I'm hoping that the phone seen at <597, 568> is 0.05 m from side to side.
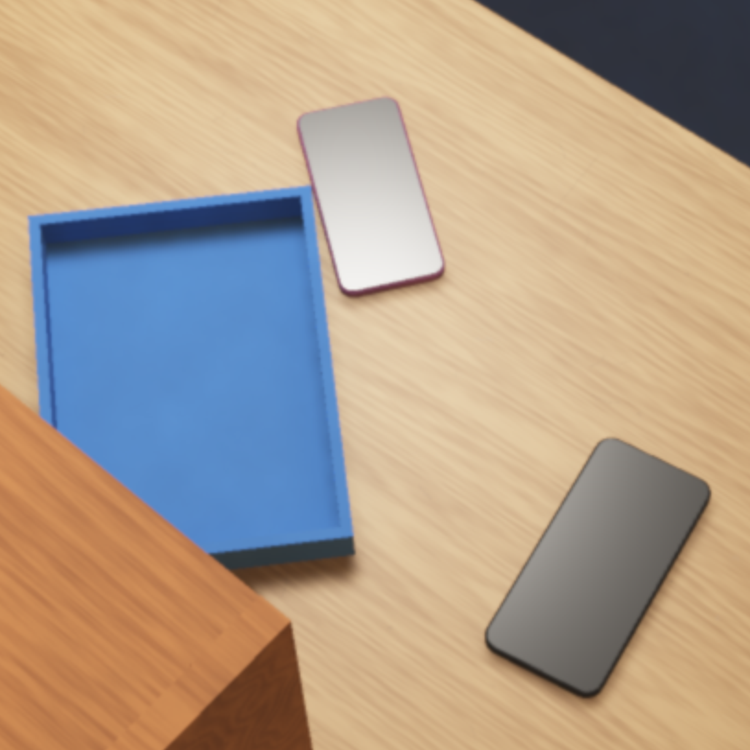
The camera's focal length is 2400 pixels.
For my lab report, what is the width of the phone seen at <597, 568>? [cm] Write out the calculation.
Distance from the camera ≈ 142.5 cm
Opposite edges: (541, 534), (654, 598)
Span in pixels = sqrt((654 - 541)^2 + (598 - 534)^2) = 130 px
Physical span = distance from the camera * span in pixels / focal length = 142.5 * 130 / 2400 = 7.7 cm
